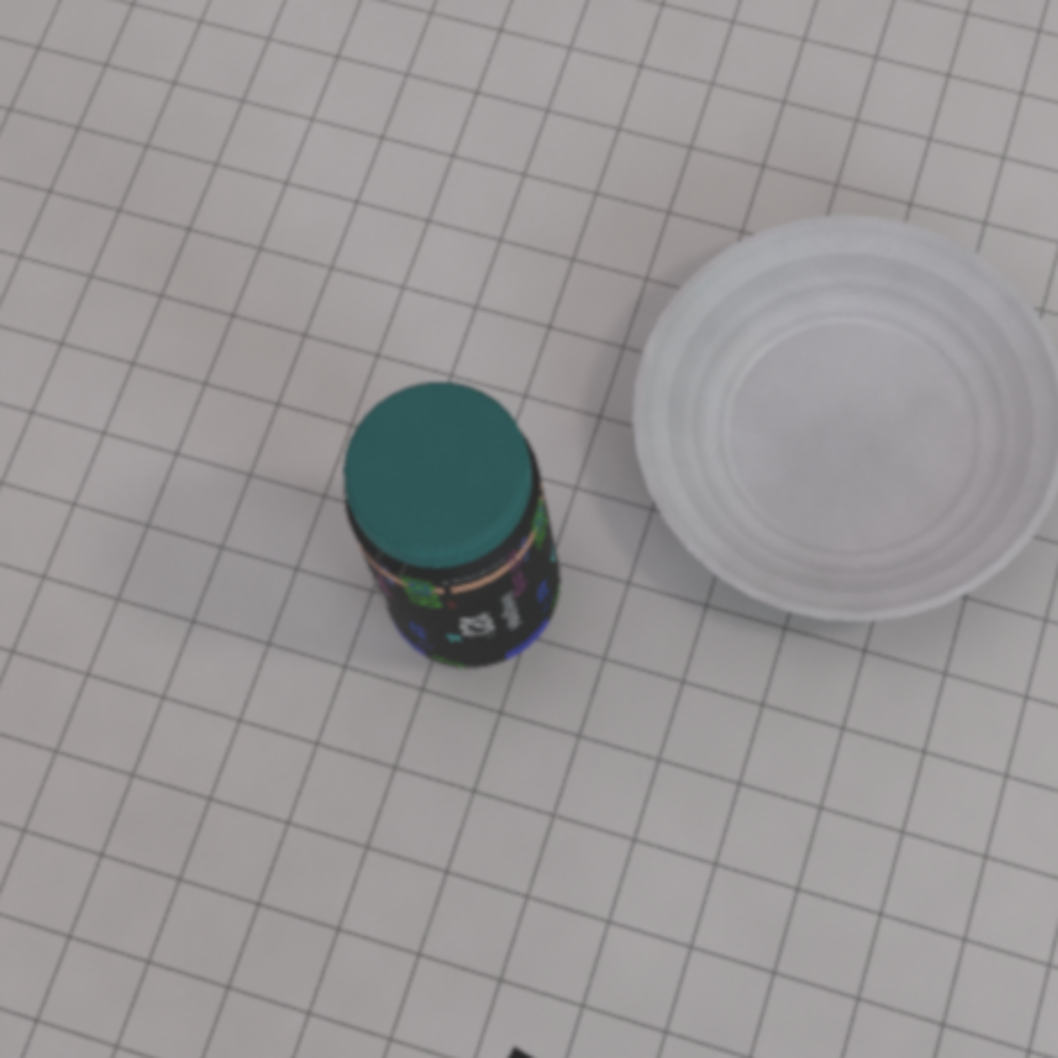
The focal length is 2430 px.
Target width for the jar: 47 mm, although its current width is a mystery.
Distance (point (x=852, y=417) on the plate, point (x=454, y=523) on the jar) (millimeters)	188
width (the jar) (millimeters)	58
